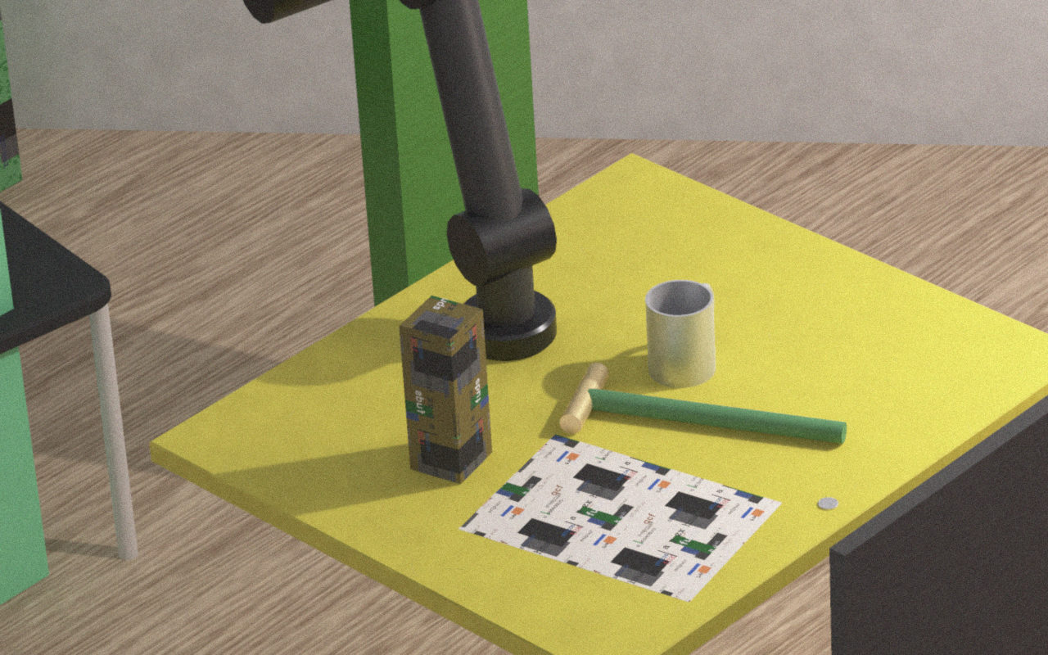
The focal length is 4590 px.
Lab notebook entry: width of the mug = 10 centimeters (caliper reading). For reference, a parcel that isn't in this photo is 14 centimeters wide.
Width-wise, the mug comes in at 10 centimeters.
